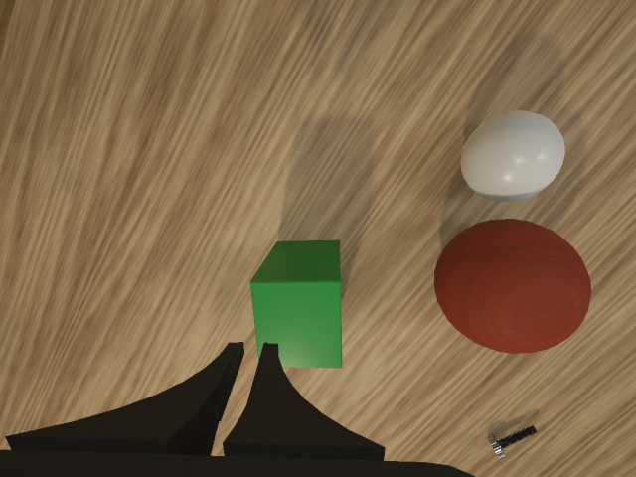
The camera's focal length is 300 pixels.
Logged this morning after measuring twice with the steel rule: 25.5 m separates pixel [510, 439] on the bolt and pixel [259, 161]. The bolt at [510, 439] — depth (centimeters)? 21.4 cm
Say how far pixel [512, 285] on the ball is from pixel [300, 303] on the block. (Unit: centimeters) 8.9 cm
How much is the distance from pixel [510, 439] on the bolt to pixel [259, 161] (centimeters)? About 25.5 cm, going by the photo. Is 25.5 m a typo?
